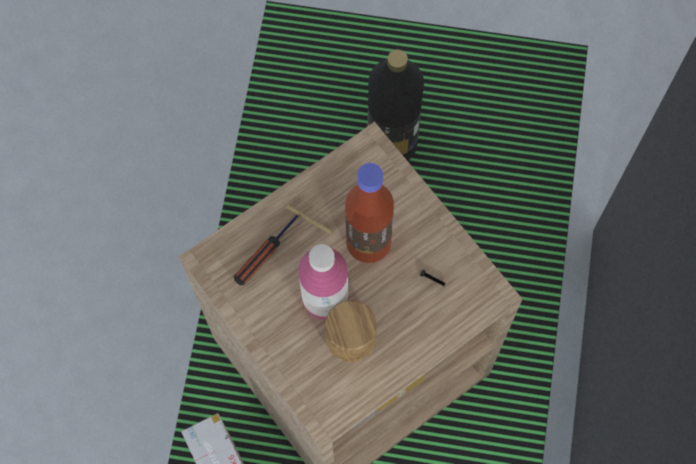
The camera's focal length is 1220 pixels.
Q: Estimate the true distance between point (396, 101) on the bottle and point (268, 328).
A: 0.49 m
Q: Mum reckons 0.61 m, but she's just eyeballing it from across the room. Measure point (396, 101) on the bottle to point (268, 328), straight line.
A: 0.49 m
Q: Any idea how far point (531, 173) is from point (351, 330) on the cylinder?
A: 0.71 m
